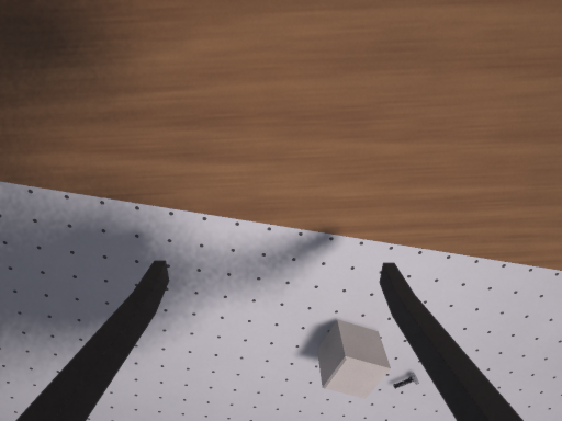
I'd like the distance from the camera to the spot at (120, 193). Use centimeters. 16.6 centimeters or so.
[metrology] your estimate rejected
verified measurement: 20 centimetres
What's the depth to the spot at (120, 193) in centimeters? The depth is 20 centimeters.
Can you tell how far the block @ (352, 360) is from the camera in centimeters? It's 22.2 centimeters away.
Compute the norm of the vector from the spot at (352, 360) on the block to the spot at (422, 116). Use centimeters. I get 15.1 centimeters.
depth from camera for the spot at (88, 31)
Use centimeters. The camera is 16.1 centimeters from the spot at (88, 31).
